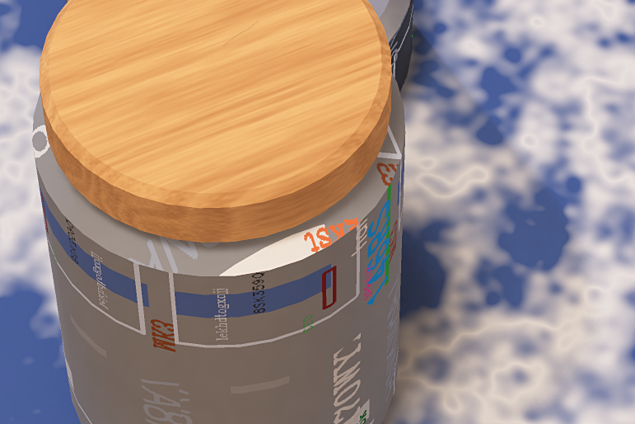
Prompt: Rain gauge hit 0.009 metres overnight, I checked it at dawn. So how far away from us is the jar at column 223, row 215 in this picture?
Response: 0.492 metres

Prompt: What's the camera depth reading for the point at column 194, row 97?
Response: 0.504 metres

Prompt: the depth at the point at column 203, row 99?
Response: 0.503 metres

